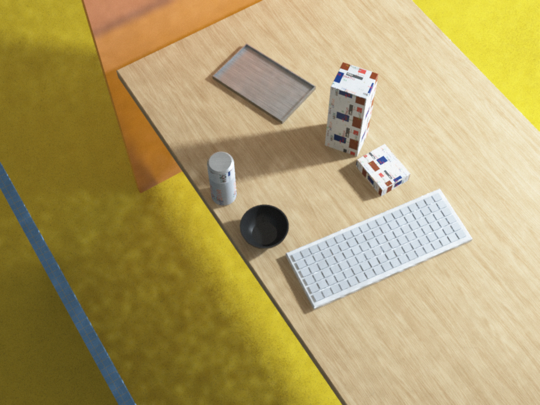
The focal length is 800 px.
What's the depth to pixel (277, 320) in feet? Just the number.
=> 7.4
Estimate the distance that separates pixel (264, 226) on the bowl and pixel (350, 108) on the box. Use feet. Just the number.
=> 1
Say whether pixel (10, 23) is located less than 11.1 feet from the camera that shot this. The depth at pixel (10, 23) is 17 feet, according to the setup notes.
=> no
